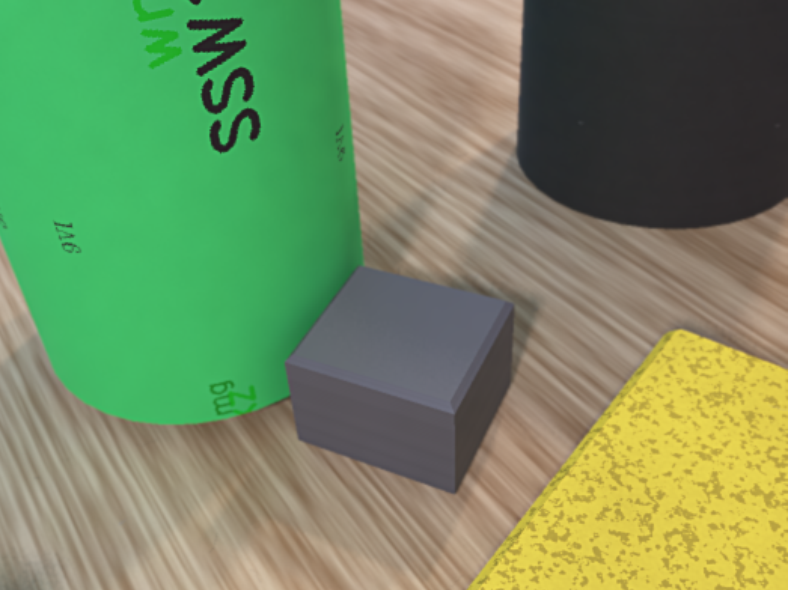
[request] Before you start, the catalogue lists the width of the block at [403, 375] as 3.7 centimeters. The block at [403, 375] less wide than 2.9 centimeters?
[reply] No
